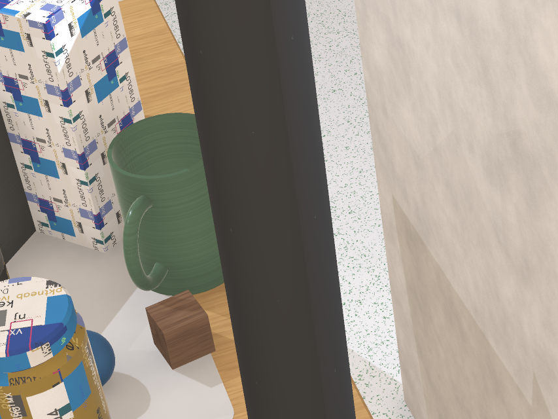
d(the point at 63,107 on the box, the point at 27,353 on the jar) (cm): 26.1
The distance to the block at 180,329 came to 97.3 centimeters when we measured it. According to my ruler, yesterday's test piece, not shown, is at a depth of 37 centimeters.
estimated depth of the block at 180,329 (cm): 97.3
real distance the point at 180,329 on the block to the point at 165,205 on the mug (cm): 8.4
